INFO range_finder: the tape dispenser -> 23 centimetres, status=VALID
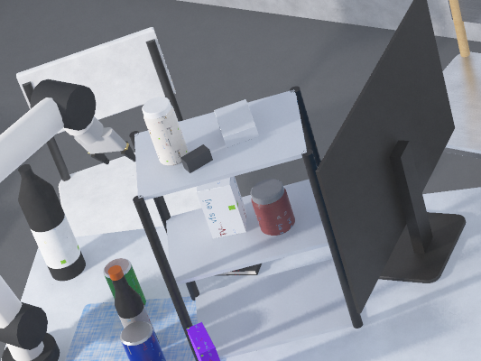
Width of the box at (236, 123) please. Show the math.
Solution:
Depth ≈ 330.2 cm
Opposite edges: (220, 128), (251, 118)
Apparent span = √((251 − 220)² + (128 − 118)²) = 33 px
Focal length ≈ 1650 px
Physical span = depth × apparent span ÷ focal length = 330.2 × 33 ÷ 1650 = 6.6 cm
